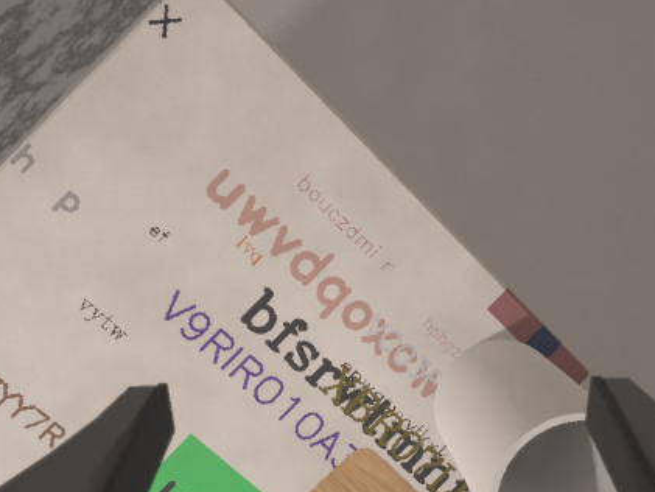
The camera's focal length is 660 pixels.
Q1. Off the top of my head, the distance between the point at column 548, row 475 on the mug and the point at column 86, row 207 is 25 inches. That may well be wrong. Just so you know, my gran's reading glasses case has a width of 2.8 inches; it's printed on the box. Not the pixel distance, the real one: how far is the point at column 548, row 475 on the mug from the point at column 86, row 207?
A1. 9.9 inches.

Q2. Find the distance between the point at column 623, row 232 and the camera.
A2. 43.7 inches.

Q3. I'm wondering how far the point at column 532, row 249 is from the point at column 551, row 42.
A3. 13.3 inches.

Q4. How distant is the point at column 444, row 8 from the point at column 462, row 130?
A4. 7.5 inches.

